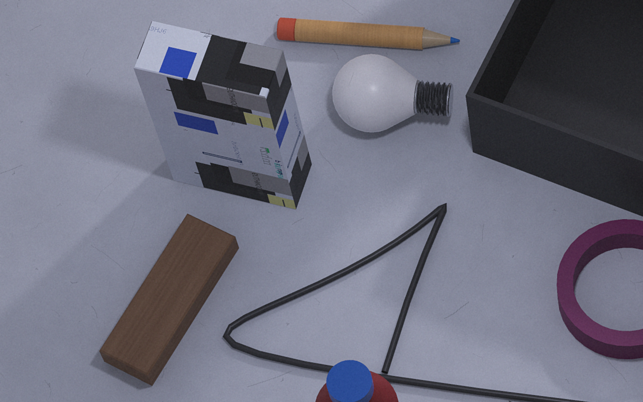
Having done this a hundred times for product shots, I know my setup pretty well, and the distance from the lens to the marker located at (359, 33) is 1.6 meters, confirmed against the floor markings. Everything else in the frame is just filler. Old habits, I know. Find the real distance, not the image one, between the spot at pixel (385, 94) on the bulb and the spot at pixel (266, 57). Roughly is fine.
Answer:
0.1 meters
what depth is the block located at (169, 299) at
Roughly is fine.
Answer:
1.5 meters
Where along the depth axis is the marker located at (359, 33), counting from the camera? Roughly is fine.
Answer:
1.6 meters
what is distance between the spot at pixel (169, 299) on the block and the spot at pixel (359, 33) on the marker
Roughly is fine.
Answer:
0.2 meters
